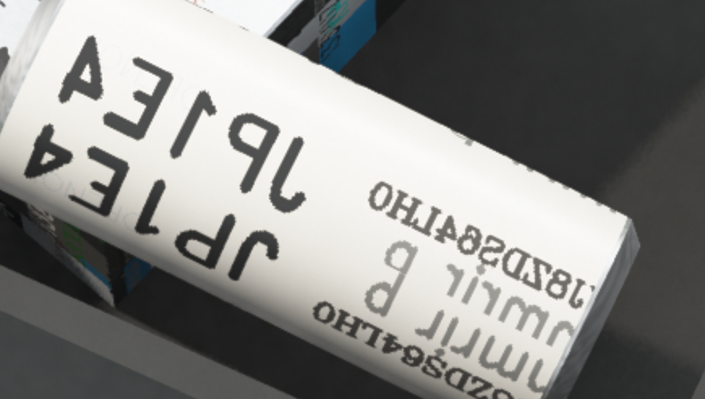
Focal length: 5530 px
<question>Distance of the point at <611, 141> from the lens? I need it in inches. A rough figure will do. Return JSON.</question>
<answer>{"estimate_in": 49}</answer>
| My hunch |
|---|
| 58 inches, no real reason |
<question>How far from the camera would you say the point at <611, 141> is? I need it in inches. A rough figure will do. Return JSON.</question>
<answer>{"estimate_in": 49}</answer>
